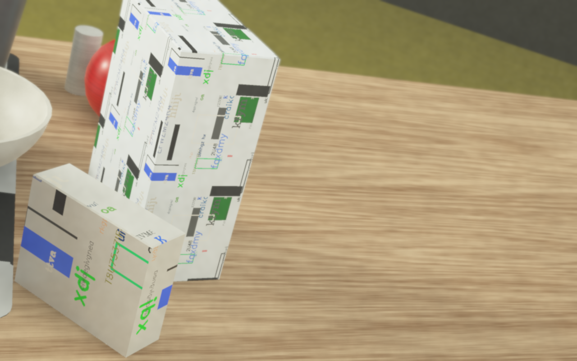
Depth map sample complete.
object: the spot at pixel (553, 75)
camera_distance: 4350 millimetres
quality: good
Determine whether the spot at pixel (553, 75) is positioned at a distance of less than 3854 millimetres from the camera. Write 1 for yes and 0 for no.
0
